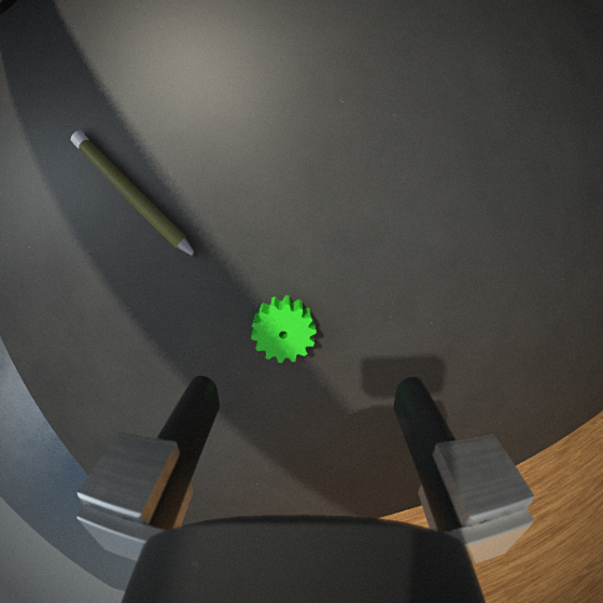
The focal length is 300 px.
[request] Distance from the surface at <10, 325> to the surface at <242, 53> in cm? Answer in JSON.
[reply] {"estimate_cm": 31.9}
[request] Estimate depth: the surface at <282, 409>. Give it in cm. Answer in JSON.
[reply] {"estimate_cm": 23.2}
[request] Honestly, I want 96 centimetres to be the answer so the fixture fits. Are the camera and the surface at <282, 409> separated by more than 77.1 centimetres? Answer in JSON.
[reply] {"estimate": false}
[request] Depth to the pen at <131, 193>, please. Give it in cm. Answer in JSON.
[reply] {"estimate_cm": 16.4}
